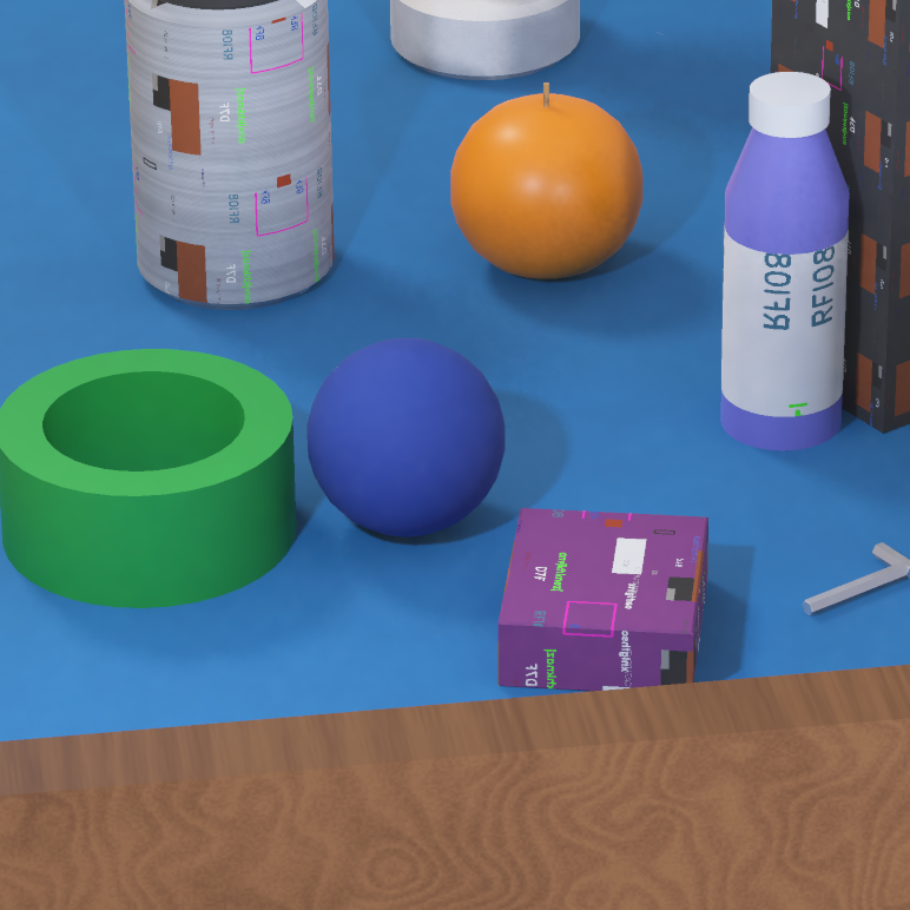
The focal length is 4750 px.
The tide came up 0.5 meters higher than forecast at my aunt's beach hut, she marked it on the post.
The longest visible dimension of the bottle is 0.15 meters.
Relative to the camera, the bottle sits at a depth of 1.79 meters.
